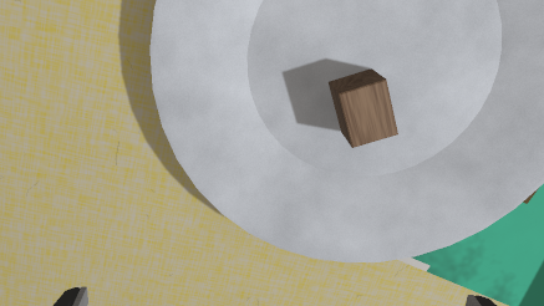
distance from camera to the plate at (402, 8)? Close to 29 cm.
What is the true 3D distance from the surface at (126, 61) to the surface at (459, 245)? Close to 26 cm.
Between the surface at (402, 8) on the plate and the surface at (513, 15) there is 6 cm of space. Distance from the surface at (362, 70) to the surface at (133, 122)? I get 14 cm.
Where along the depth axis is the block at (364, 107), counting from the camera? 26 cm.
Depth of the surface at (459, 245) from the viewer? 33 cm.
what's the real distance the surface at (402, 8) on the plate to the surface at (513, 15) Straight line: 6 cm.
